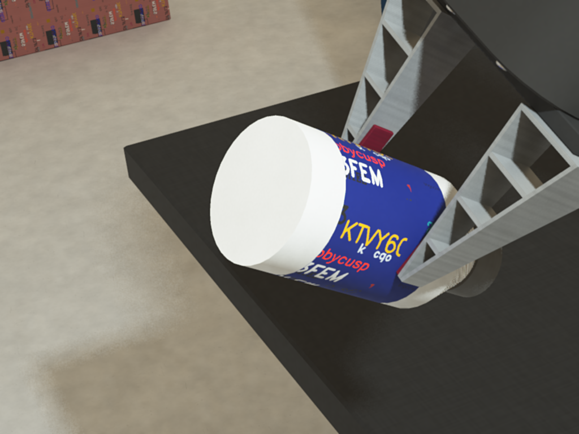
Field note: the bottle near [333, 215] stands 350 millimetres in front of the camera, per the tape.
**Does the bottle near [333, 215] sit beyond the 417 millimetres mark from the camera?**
no

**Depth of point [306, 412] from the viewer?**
about 1756 millimetres

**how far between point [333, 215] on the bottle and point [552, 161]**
about 440 millimetres

